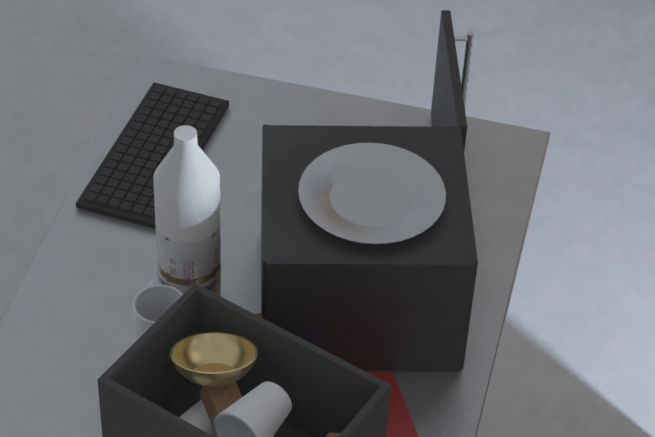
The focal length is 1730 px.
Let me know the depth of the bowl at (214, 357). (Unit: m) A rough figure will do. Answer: 2.2 m
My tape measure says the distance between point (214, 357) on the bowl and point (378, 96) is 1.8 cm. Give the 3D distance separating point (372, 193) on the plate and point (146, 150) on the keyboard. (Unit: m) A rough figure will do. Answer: 0.5 m
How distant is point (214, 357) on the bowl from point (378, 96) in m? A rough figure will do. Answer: 1.8 cm can't be right. It looks like about 1.8 m.
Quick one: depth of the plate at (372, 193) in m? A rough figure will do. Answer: 2.3 m
